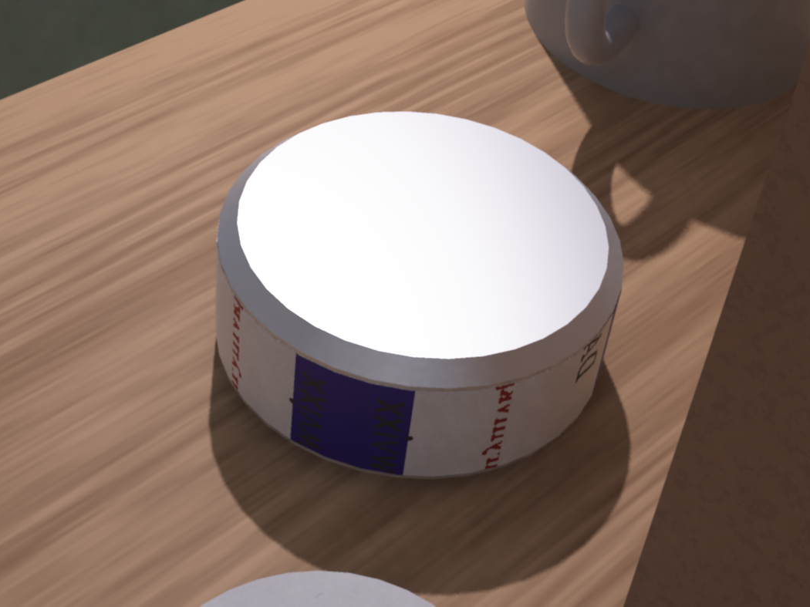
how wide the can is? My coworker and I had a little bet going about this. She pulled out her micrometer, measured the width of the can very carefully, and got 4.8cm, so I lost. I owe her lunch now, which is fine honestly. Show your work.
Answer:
Physical span = 4.8 cm (from the question)
There's nothing to calculate: the width is 4.8 cm.
